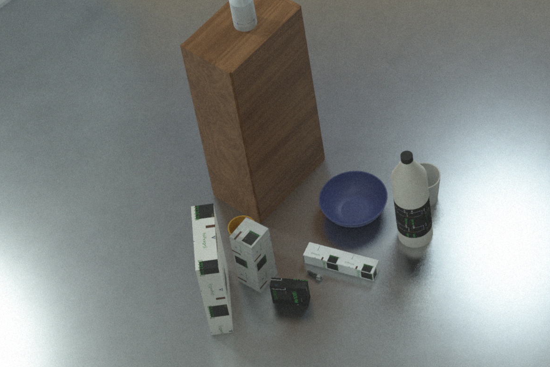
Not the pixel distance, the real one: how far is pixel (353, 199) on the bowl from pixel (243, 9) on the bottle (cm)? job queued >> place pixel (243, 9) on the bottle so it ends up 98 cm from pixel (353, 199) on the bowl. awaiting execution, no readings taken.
Around 68 centimetres.
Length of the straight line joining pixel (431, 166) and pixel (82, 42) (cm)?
Around 112 centimetres.
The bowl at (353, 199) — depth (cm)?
Around 576 centimetres.
